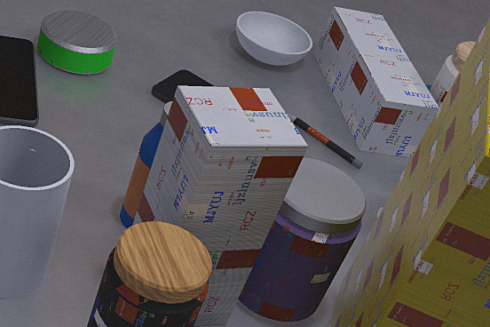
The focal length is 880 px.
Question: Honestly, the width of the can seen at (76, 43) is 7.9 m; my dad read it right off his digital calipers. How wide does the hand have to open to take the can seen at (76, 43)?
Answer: Roughly 0.083 m. The 7.9 m figure must have the wrong number or unit.

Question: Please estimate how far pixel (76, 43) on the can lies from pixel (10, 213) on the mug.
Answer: About 0.356 m, straight-line.

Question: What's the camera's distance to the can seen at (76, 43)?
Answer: Approximately 0.94 m.

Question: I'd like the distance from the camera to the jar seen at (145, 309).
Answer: It's 0.578 m away.

